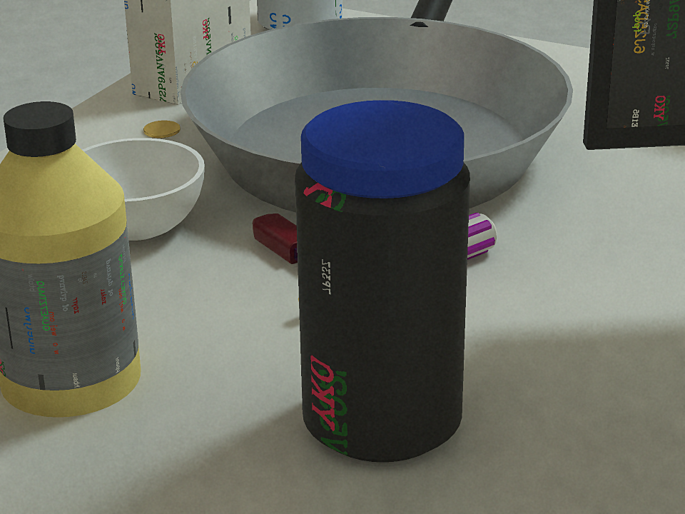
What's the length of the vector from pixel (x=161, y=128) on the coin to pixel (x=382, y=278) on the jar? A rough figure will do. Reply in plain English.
The straight-line distance between pixel (x=161, y=128) on the coin and pixel (x=382, y=278) on the jar is 0.4m.

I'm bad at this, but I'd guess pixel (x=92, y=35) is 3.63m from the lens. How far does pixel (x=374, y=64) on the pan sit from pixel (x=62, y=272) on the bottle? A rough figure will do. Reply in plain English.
The distance from pixel (x=62, y=272) on the bottle to pixel (x=374, y=64) on the pan is 0.41m.

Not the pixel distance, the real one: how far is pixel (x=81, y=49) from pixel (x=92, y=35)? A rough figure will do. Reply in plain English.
As the crow flies, pixel (x=81, y=49) to pixel (x=92, y=35) is 0.1m.

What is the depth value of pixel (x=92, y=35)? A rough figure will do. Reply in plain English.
The range from the camera to pixel (x=92, y=35) is 3.66m.

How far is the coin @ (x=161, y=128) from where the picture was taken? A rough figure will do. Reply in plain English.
The coin @ (x=161, y=128) sits 0.95m from the camera.

